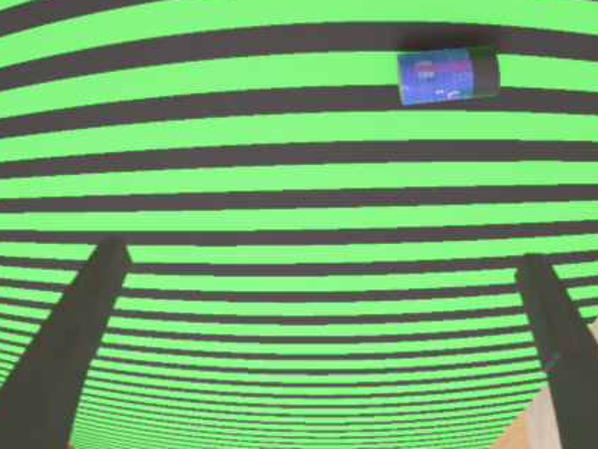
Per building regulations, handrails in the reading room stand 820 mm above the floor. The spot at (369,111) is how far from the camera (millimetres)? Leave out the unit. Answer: 236
